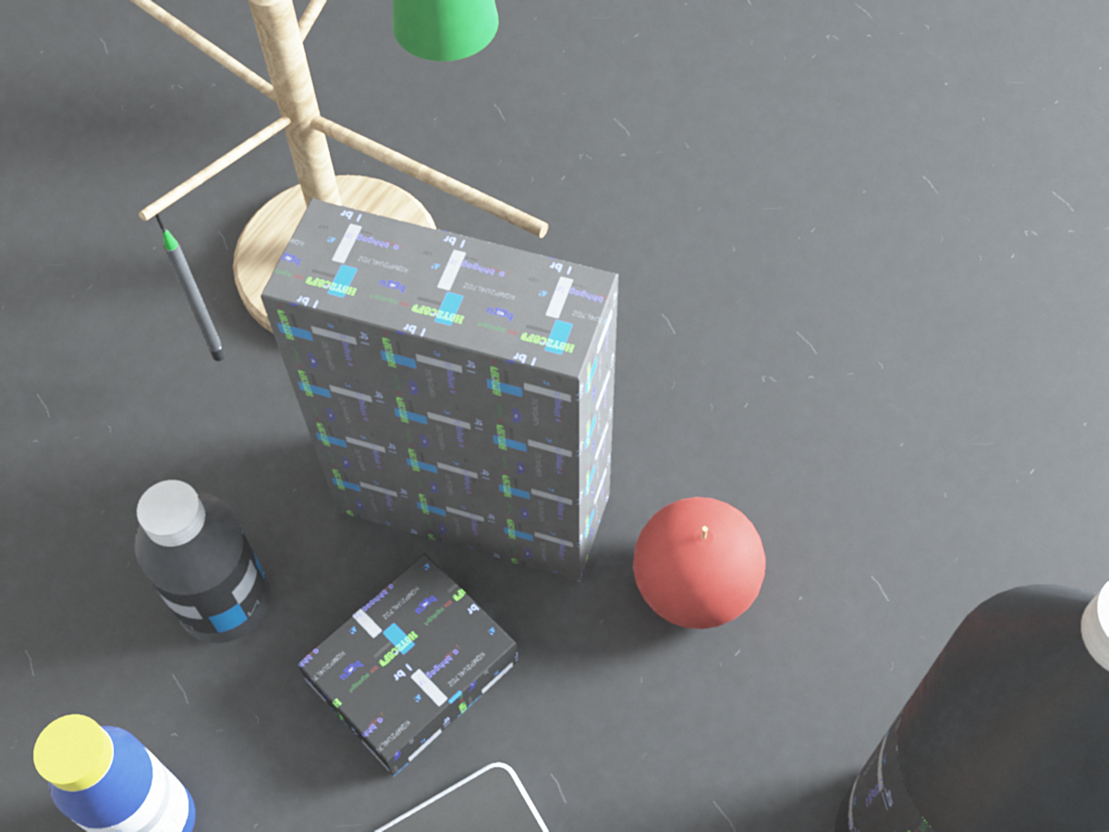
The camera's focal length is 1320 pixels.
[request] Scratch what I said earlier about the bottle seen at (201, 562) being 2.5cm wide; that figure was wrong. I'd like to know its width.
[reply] I'd put it at 5.1cm.
